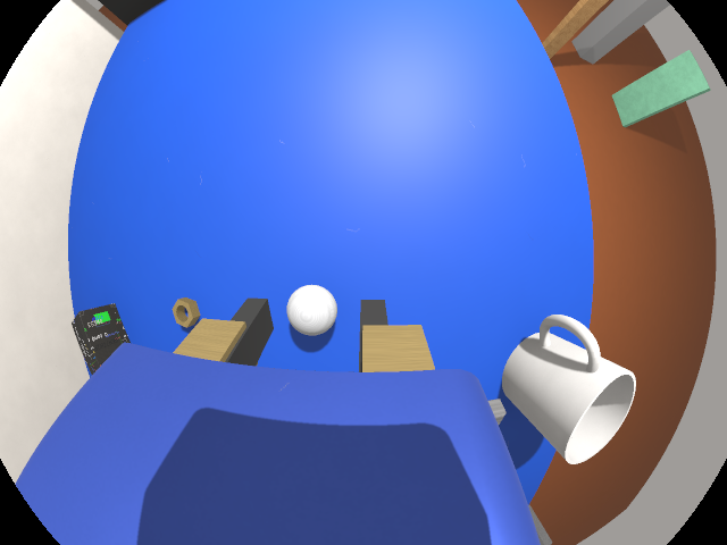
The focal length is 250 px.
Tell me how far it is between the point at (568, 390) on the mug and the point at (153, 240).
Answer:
About 40.8 cm
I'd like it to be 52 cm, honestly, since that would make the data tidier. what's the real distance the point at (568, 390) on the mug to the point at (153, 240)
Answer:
About 40.8 cm
